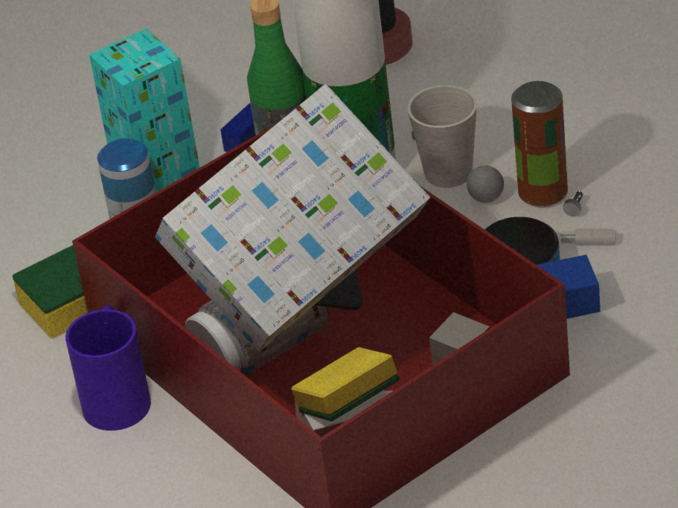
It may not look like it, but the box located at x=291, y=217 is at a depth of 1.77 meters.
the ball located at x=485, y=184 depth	1.96 meters
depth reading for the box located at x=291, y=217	1.77 meters
